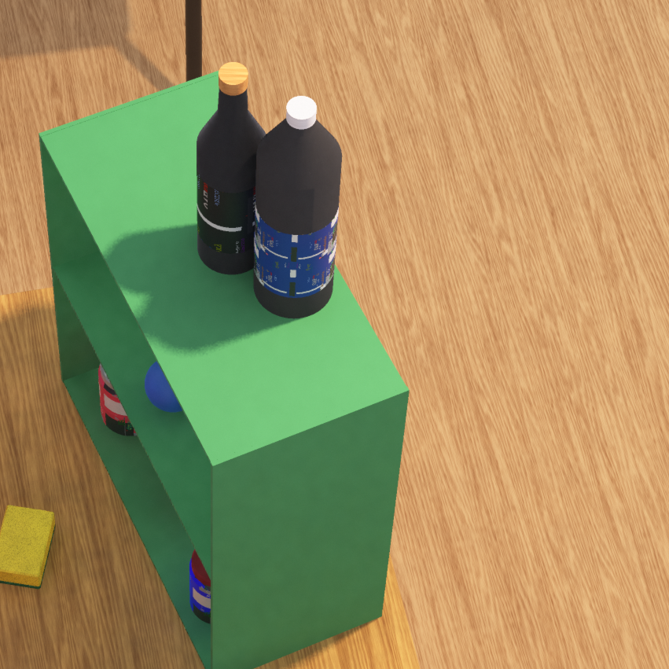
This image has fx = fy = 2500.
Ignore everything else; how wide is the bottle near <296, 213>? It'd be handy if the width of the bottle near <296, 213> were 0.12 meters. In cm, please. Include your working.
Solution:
Distance ≈ 259.6 cm
Opposite edges: (255, 205), (338, 208)
Size in pixels = √((338 − 255)² + (208 − 205)²) = 83 px
Physical size = distance × size in pixels ÷ focal length = 259.6 × 83 ÷ 2500 = 8.6 cm
